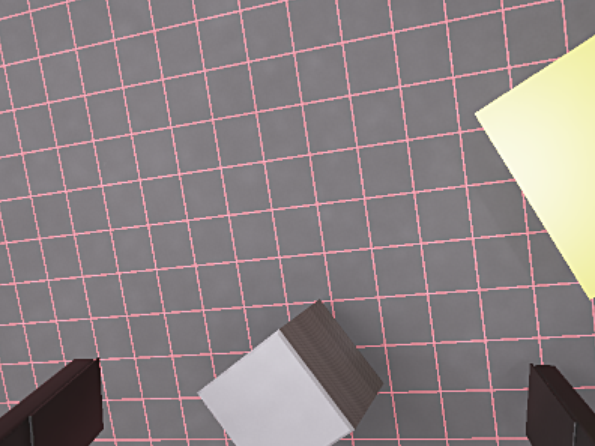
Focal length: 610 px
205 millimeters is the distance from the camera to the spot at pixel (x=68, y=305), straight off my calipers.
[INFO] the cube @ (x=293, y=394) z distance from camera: 145 millimeters
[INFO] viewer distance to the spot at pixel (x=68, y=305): 205 millimeters
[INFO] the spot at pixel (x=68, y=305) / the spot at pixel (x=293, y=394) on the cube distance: 95 millimeters
